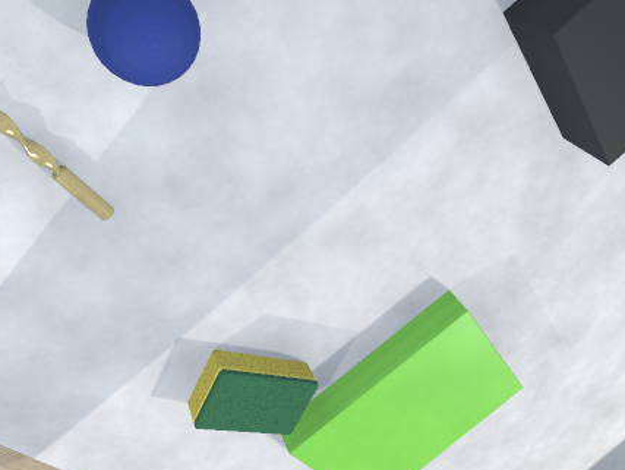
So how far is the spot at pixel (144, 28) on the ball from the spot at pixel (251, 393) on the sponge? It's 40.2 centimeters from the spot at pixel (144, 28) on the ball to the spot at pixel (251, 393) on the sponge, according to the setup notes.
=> I get 40.2 centimeters.
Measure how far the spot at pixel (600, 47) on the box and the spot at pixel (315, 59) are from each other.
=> Straight line: 26.1 centimeters.
